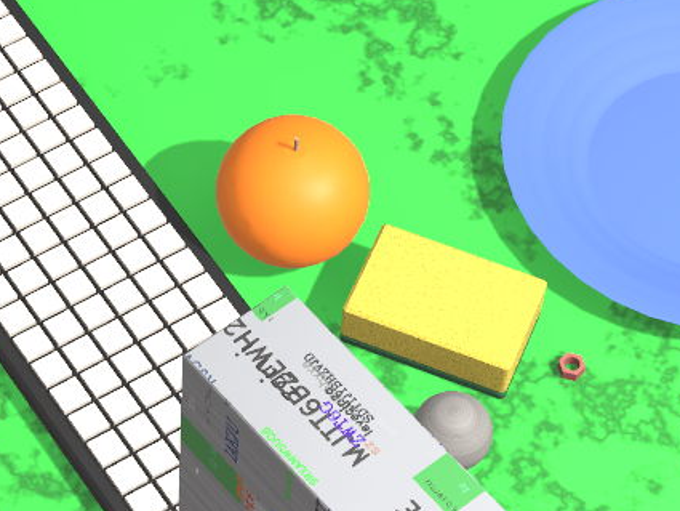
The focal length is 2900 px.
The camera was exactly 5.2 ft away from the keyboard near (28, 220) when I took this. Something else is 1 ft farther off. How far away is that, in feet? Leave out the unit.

6.2

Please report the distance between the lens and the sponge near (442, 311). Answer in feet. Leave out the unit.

5.1

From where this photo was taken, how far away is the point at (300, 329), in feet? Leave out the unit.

4.1

